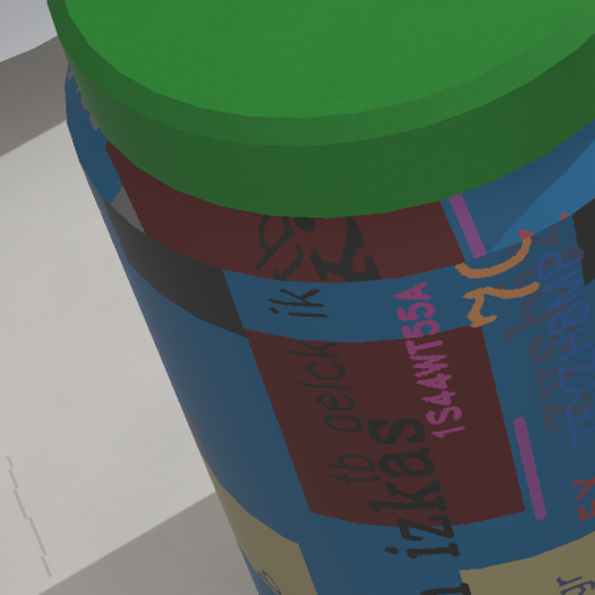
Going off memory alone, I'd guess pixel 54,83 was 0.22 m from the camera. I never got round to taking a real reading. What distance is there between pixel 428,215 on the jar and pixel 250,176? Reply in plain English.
Measured point to point, pixel 428,215 on the jar and pixel 250,176 are 0.019 m apart.

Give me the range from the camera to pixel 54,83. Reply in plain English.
Relative to the camera, pixel 54,83 sits at a depth of 0.434 m.

